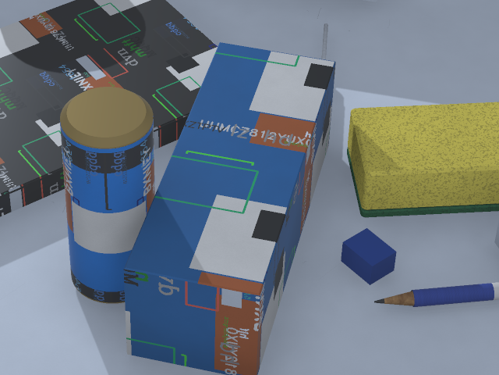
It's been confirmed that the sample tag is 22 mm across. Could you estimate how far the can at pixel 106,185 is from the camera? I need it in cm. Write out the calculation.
True size ≈ 5.2 cm
Opposite edges: (66, 196), (154, 194)
Size in pixels = √((154 − 66)² + (196 − 194)²) = 88 px
Focal length ≈ 1510 px
Depth = focal length × true size ÷ size in pixels = 1510 × 5.2 ÷ 88 = 89.2 cm
